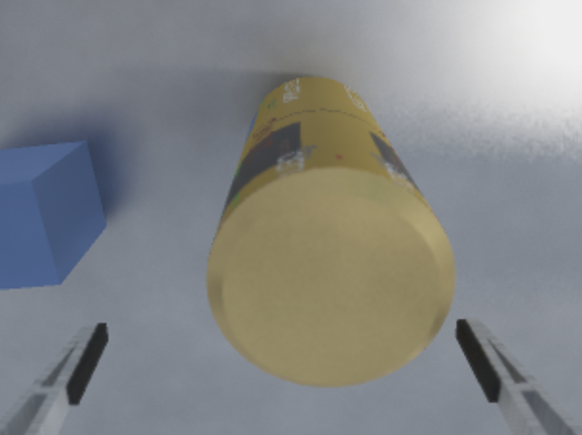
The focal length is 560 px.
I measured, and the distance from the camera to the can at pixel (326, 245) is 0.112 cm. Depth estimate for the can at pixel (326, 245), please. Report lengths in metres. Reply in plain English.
0.112 cm can't be right. It looks like about 0.112 metres.
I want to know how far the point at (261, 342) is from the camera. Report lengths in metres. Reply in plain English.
Depth: 0.12 metres.
